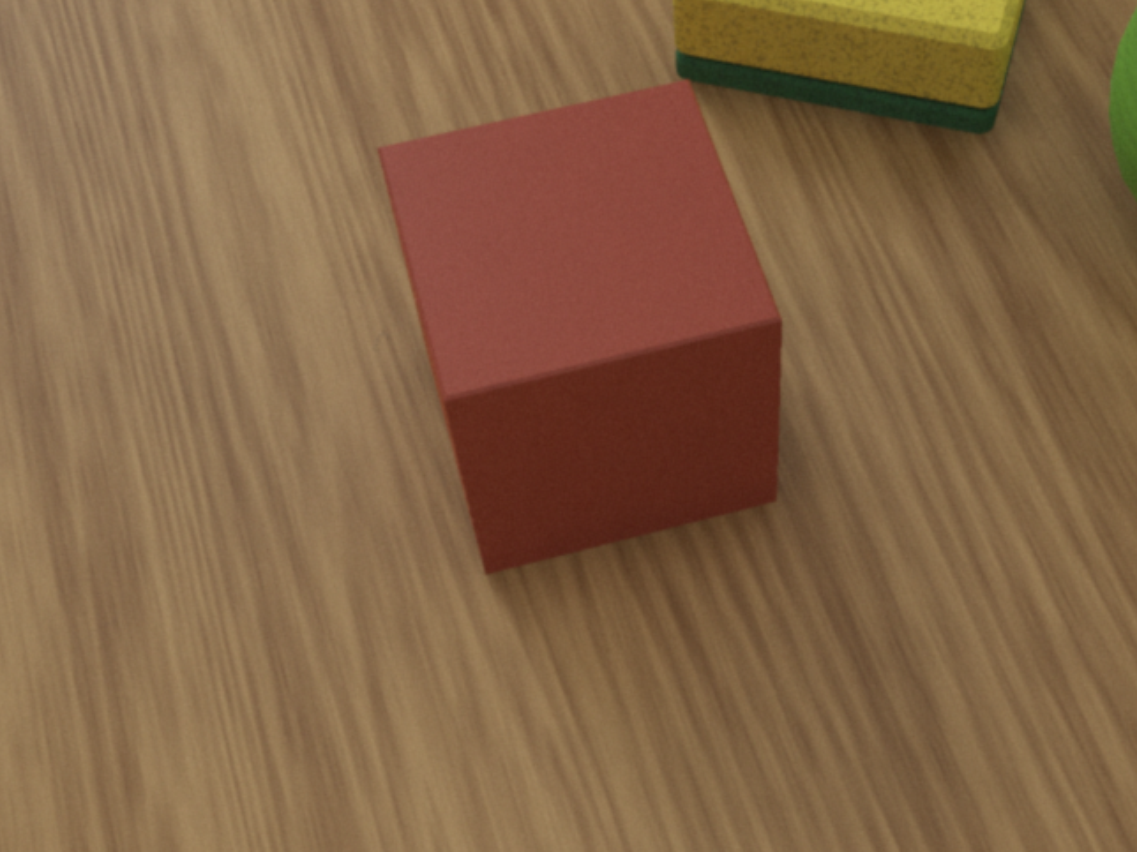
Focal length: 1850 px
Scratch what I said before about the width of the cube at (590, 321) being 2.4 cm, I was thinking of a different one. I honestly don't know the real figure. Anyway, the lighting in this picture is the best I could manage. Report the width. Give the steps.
Distance ≈ 26.8 cm
Opposite edges: (429, 361), (764, 277)
Size in pixels = √((764 − 429)² + (361 − 277)²) = 345 px
Real size = distance × size in pixels / focal length = 26.8 × 345 / 1850 = 5.0 cm
